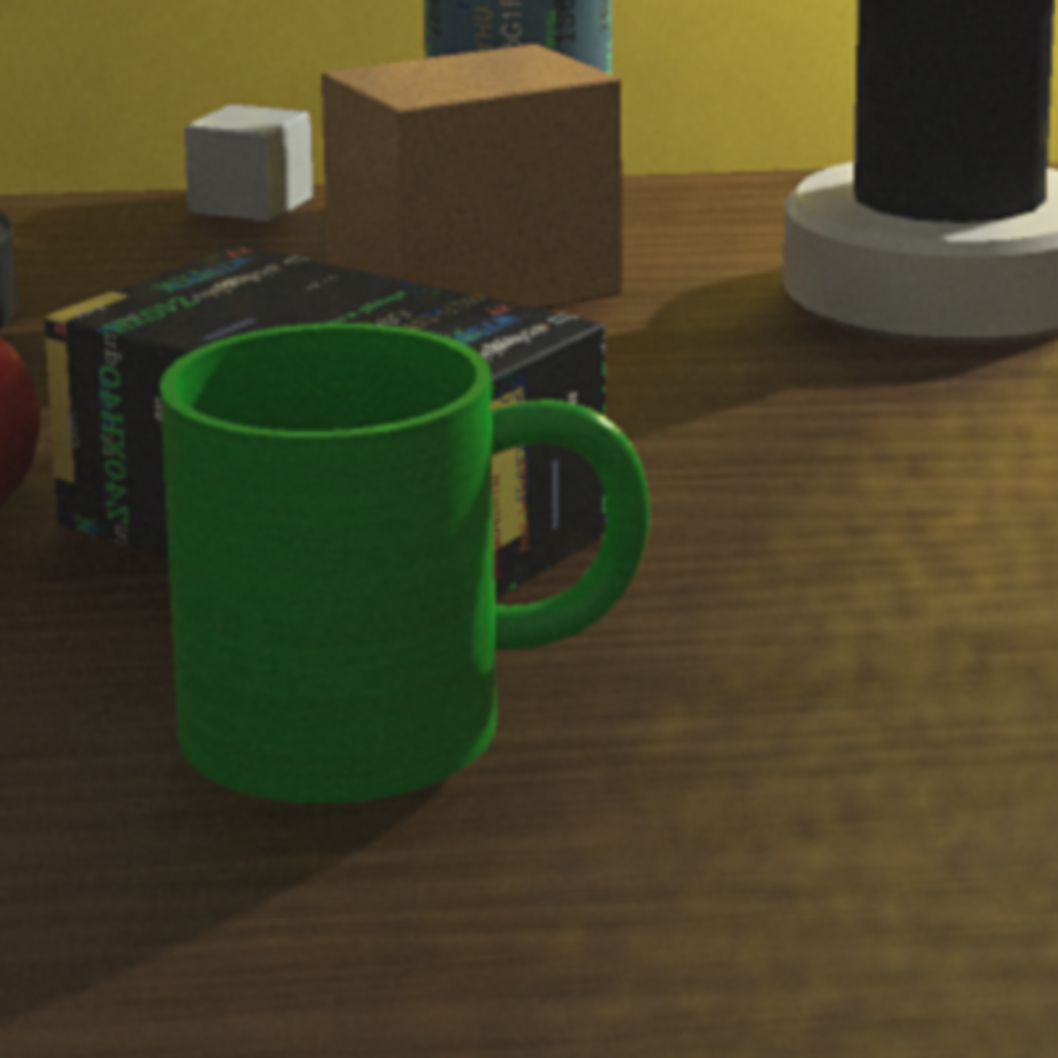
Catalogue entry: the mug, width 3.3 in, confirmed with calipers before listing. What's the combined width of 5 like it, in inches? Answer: 16.5
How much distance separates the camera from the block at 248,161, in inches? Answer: 30.7
